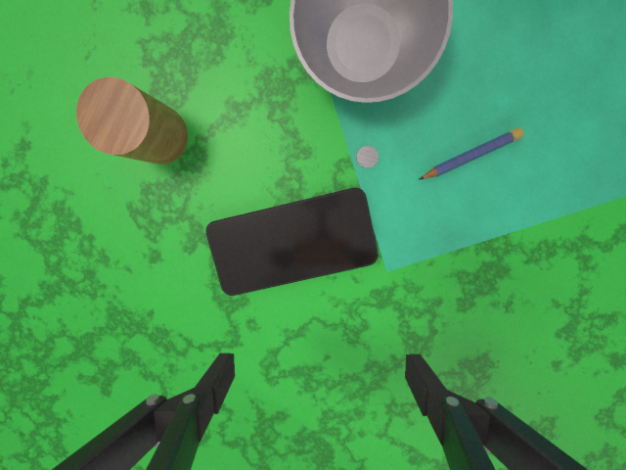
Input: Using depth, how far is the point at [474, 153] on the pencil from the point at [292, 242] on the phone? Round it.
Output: Close to 18 cm.
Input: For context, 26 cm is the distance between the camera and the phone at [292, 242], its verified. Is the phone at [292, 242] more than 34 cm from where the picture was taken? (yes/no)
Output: No
